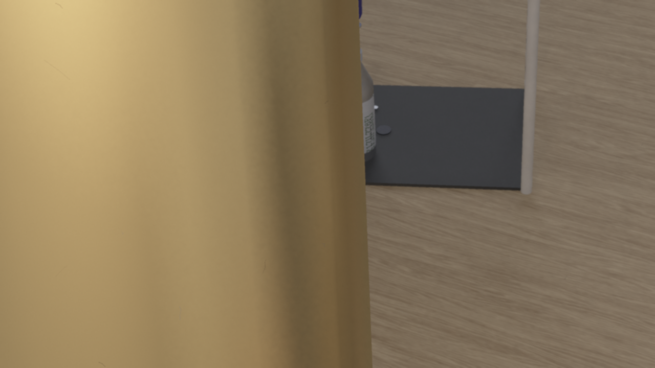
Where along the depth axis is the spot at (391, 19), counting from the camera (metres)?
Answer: 2.292 meters
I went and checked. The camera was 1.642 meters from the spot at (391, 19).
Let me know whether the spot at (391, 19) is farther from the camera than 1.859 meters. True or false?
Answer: False
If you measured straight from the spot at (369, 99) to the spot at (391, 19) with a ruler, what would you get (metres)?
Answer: 0.294 meters
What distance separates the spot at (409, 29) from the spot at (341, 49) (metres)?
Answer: 1.474 meters
